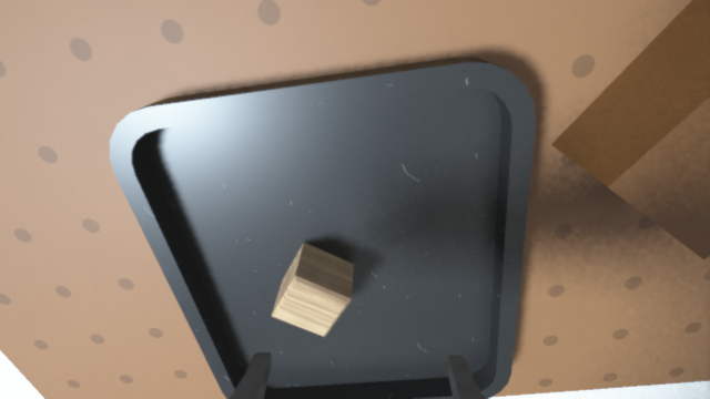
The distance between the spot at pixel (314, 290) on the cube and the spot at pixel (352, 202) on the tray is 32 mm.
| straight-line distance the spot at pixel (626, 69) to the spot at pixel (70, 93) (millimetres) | 166 |
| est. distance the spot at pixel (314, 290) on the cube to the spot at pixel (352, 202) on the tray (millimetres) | 32 |
